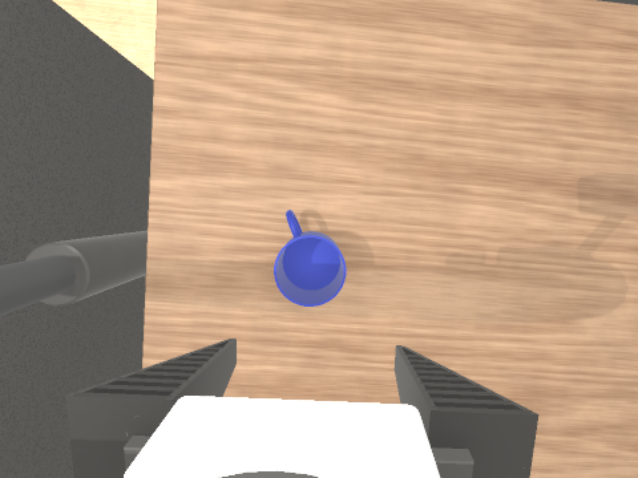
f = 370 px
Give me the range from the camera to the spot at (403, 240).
0.542 m

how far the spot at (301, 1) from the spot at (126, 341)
1.002 m

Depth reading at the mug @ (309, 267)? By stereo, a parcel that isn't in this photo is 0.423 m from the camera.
0.541 m

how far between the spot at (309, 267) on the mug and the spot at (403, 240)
0.146 m

